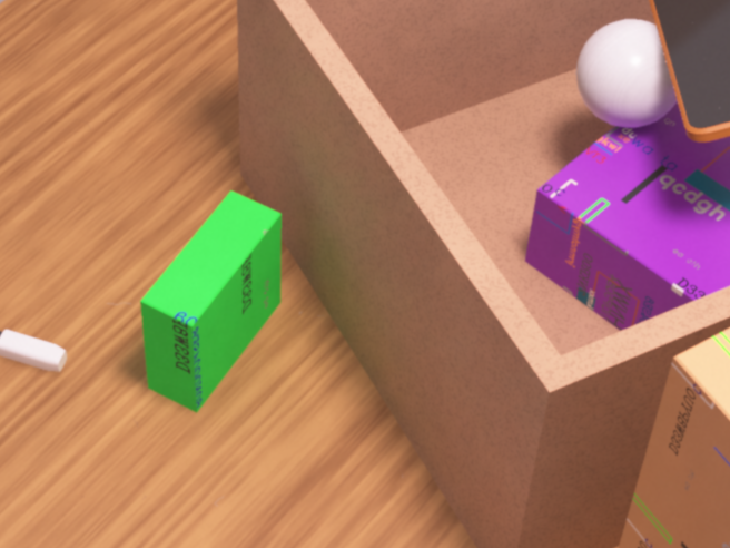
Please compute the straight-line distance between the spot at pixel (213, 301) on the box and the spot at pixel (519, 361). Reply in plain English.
The distance is about 18.8 cm.

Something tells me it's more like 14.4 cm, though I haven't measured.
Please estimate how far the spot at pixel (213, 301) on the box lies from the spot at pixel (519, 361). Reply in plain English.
roughly 18.8 cm

